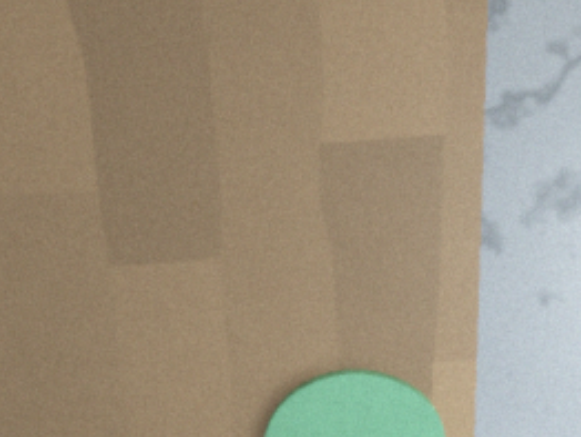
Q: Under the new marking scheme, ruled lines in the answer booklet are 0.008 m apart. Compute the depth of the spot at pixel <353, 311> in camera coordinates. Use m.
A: About 0.408 m
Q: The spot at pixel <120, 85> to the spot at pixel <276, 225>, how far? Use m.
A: About 0.088 m
